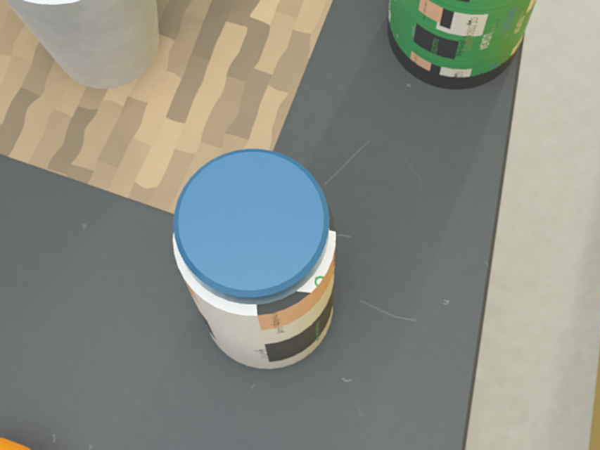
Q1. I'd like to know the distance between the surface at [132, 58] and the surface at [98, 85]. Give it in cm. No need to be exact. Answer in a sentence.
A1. The distance is about 3 centimeters.

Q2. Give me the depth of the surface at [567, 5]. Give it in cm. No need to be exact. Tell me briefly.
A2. 126 centimeters.

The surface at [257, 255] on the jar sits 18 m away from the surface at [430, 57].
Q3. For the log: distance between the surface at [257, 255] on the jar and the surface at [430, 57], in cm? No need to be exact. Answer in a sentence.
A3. It looks closer to 18 centimeters, so I'd double-check that 18 m.

